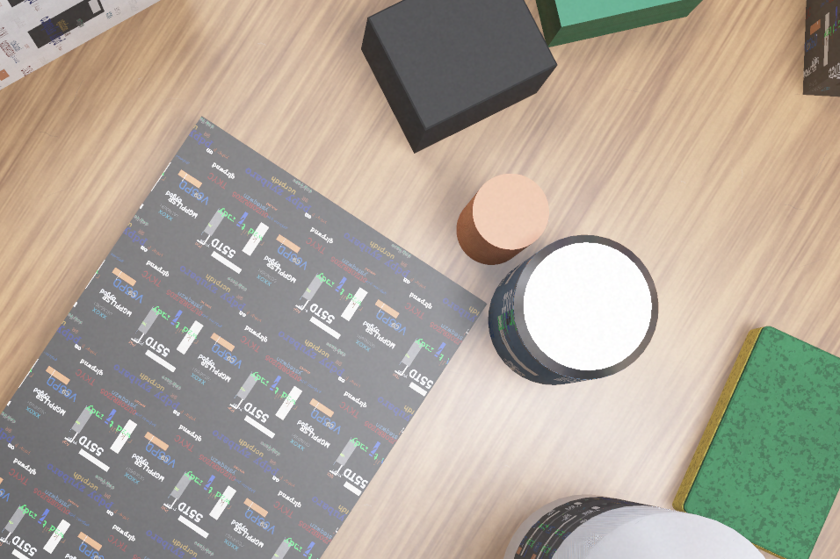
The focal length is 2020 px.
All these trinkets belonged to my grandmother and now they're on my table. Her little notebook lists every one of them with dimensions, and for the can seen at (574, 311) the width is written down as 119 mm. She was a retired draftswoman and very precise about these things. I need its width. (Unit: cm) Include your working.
Real size ≈ 11.9 cm (from the question)
Answer: 11.9 cm
